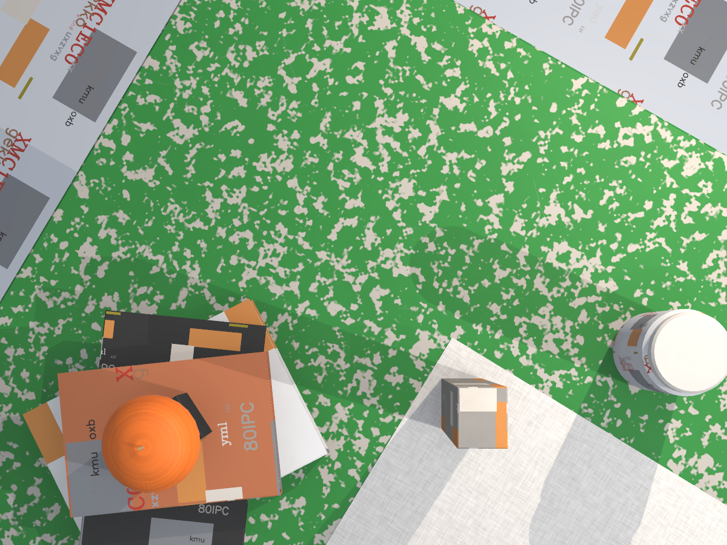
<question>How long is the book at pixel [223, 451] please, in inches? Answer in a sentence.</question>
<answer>Along its longest axis, the book at pixel [223, 451] measures 6.9 inches.</answer>
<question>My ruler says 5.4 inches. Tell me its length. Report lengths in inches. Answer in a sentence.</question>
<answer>The span of the book at pixel [223, 451] along its longest direction is 5.4 inches.</answer>
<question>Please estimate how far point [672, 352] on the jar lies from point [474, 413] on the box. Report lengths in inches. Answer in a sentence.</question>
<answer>The vector from point [672, 352] on the jar to point [474, 413] on the box has a length of 5.3 inches.</answer>
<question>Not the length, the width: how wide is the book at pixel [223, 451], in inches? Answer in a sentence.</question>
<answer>The true width of the book at pixel [223, 451] is 3.6 inches.</answer>
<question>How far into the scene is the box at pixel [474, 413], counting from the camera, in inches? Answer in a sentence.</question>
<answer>Relative to the camera, the box at pixel [474, 413] sits at a depth of 25.5 inches.</answer>
